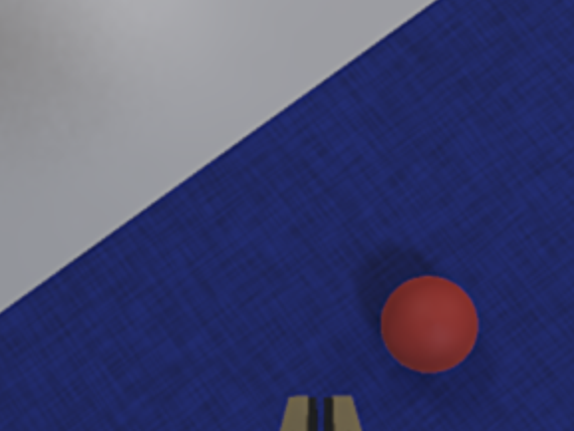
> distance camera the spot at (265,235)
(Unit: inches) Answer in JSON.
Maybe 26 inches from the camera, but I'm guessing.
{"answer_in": 13.2}
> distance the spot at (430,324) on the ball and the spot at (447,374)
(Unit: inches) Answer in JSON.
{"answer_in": 1.9}
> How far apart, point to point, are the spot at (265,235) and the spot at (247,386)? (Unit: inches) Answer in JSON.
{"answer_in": 2.9}
